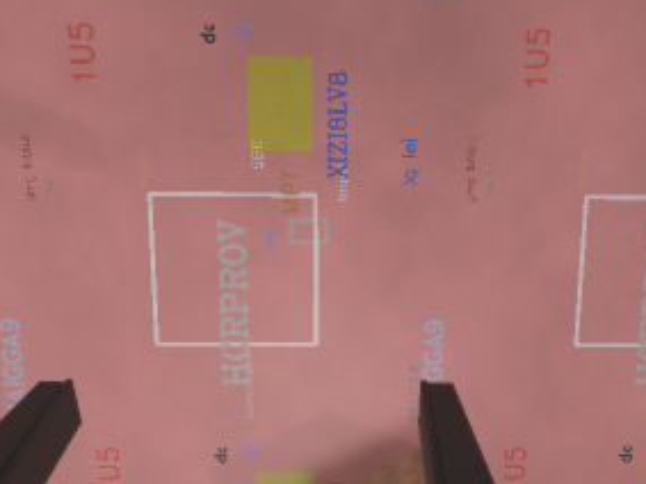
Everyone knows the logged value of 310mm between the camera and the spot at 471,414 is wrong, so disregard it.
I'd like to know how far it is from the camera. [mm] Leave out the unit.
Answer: 226
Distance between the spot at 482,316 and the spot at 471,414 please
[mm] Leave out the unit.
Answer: 39
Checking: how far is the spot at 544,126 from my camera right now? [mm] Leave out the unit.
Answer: 200
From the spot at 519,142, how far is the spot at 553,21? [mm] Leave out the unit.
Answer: 42
